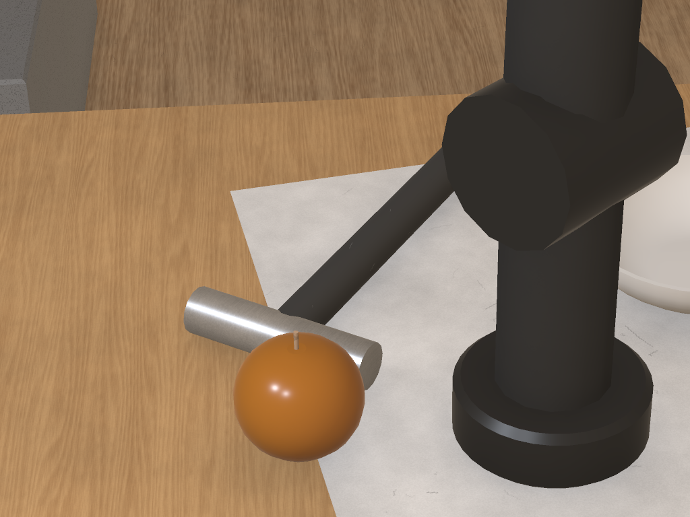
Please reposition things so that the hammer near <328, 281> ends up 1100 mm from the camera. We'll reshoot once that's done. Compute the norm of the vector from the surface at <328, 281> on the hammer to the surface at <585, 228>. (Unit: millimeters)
Somewhere around 214 mm.
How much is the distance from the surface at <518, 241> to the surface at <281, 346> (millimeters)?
It's about 142 mm.
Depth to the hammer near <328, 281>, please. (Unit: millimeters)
1037 mm, roughly.
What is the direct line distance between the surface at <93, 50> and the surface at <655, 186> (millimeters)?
I'd say 1693 mm.
